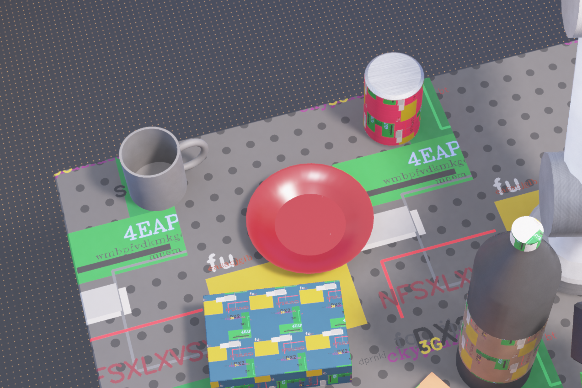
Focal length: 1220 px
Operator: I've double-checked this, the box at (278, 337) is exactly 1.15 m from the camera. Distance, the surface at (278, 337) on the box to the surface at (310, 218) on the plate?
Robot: Straight line: 0.16 m.
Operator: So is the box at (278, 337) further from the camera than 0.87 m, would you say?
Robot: Yes
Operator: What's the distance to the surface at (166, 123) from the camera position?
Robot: It's 2.03 m away.
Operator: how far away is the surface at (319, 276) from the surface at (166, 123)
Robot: I get 0.86 m.
